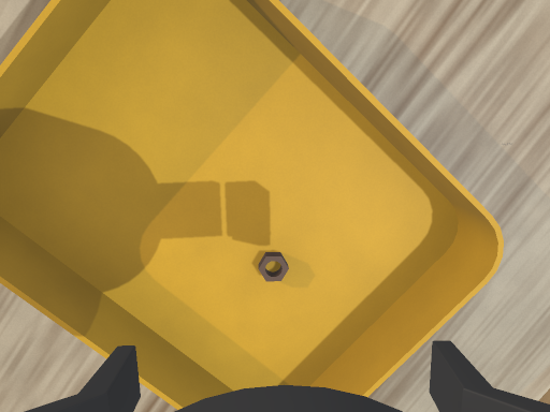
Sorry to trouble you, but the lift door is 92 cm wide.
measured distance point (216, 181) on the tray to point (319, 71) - 6.9 cm
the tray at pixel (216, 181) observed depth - 21 cm
